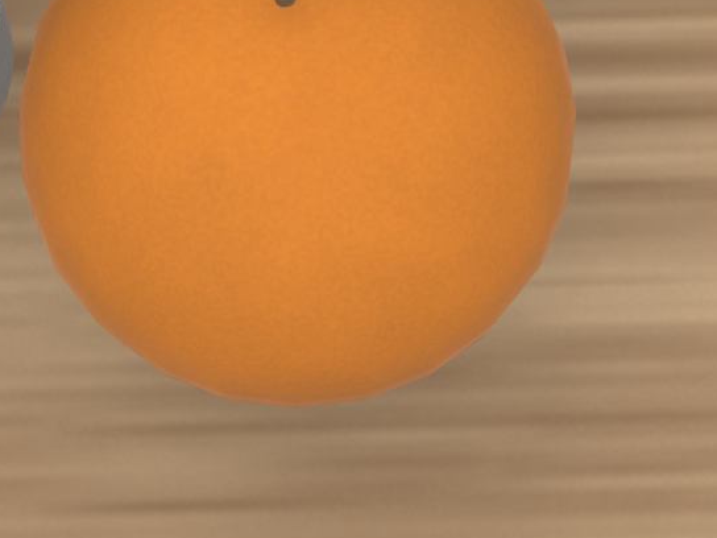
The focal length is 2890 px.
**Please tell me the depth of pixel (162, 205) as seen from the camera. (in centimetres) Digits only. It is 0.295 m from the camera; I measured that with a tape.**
29.5

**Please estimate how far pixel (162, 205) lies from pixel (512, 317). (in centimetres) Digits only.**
6.1

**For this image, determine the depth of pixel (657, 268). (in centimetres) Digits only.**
34.4

